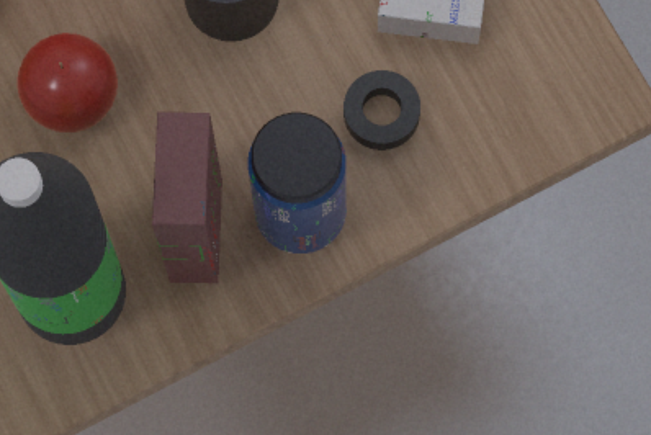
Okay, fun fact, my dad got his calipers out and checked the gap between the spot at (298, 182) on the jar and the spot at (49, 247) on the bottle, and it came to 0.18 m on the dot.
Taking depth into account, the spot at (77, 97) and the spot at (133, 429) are 0.6 m apart.
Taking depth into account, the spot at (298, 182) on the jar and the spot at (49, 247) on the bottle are 0.18 m apart.
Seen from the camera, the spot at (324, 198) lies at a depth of 1.48 m.
